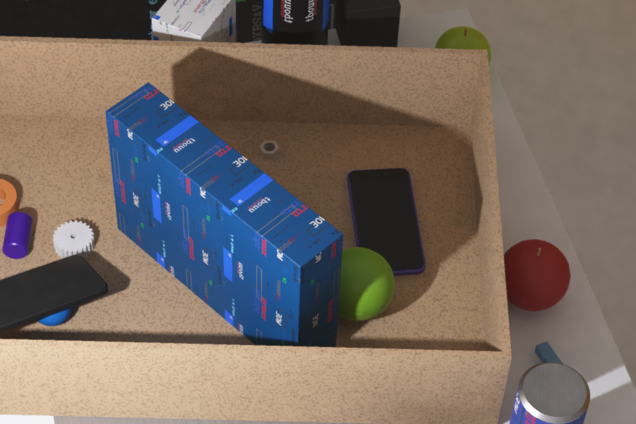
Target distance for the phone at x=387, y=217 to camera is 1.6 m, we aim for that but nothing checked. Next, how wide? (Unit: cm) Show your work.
Distance from the camera: about 173.5 cm
Edge pixels: (353, 228), (417, 217)
Span in the image = sqrt((417 - 353)^2 + (228 - 217)^2) = 65 px
Focal length: about 1620 px
Physical span = distance from the camera * span in the image / focal length = 173.5 * 65 / 1620 = 7.0 cm
